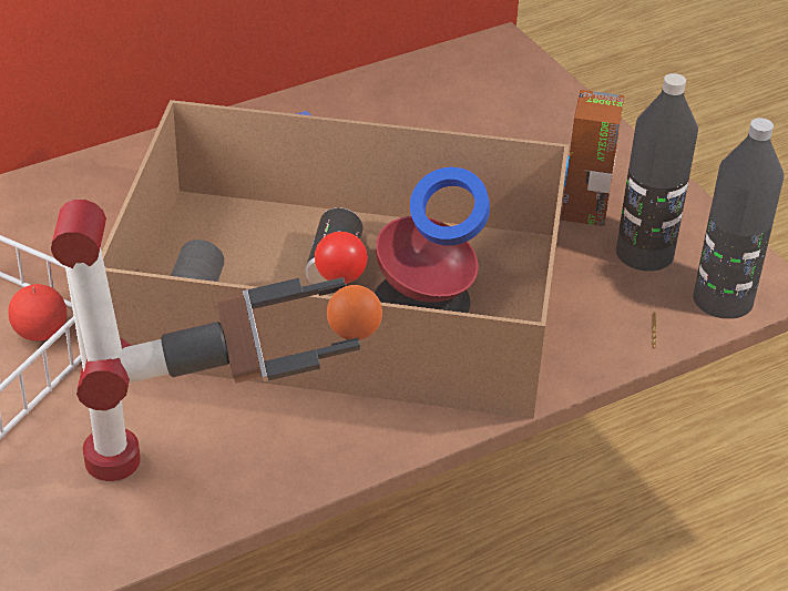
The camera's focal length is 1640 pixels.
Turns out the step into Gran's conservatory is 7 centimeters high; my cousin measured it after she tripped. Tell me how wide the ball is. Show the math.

Distance ≈ 193.7 cm
Edge pixels: (327, 312), (381, 312)
Size in the image = 381 − 327 = 54 px
Actual size = distance × size in the image / focal length = 193.7 × 54 / 1640 = 6.4 cm
